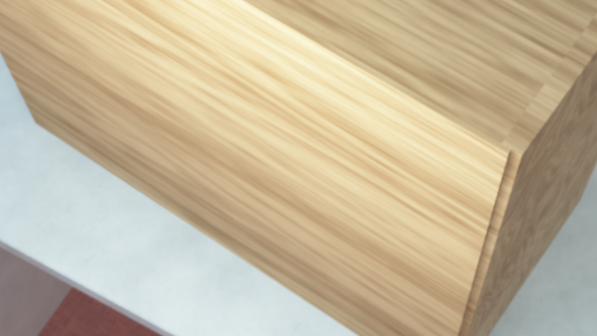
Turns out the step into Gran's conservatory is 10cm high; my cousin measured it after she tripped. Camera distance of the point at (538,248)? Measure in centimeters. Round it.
95cm
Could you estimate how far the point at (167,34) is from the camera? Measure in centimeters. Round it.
75cm
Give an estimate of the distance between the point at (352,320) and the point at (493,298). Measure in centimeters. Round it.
17cm
